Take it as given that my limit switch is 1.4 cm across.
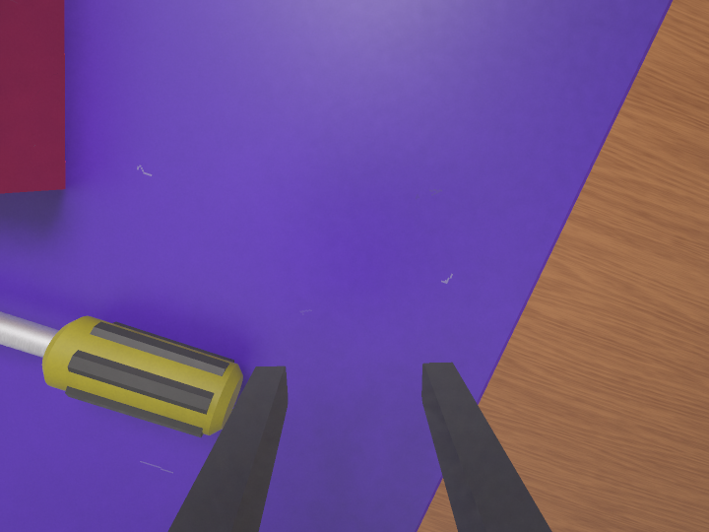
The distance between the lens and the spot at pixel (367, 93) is 12.5 cm.
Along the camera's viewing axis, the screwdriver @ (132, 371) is 12.2 cm out.
